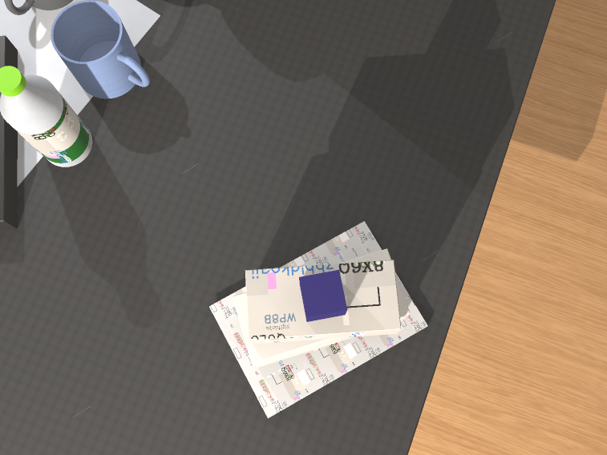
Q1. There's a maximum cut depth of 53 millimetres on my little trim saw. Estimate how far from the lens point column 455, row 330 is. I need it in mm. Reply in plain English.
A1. 1554 millimetres, roughly.

